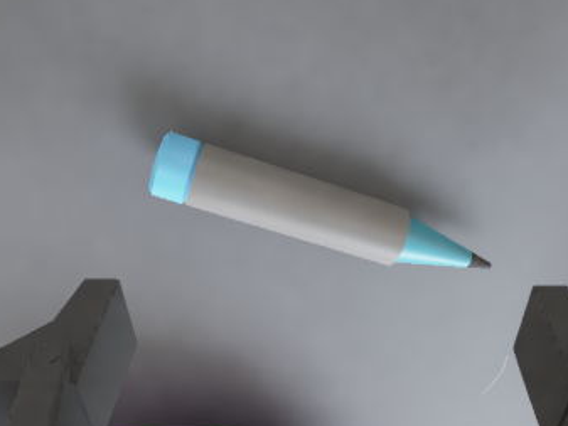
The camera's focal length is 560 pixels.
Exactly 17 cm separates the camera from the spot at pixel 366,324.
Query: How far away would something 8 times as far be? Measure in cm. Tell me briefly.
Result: Going by the figure you gave, it's 136 centimeters.
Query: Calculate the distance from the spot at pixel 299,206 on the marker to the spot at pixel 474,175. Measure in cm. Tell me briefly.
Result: It comes to 4.4 centimeters.
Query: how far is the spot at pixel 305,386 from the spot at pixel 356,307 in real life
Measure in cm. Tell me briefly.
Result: It comes to 4.4 centimeters.
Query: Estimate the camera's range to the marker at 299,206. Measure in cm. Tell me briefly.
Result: 12.6 centimeters from the camera.
